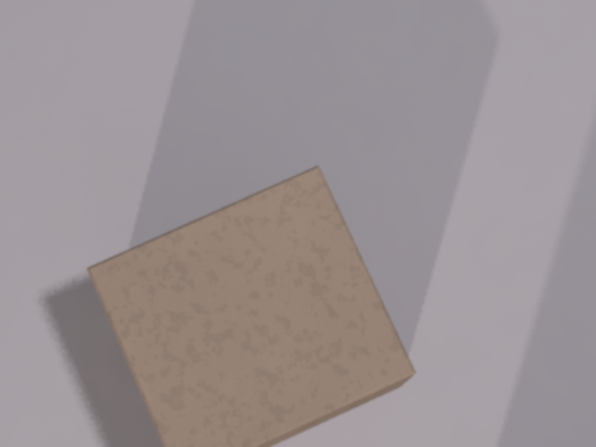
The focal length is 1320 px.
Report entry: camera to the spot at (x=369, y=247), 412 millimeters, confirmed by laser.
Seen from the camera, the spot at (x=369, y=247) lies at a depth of 412 millimeters.
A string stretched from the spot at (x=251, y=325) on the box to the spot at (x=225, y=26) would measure 119 millimeters.
